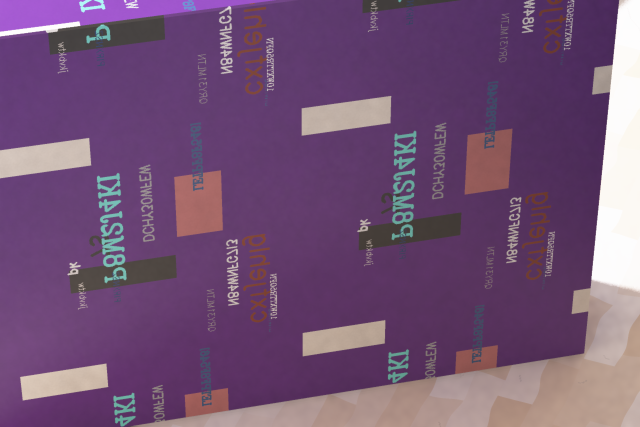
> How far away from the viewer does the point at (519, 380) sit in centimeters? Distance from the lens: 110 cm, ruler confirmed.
110 cm.
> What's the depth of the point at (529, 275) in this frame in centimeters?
107.3 cm.
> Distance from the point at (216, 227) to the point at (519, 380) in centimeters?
17.5 cm.
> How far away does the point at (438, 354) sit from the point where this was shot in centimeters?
109.1 cm.
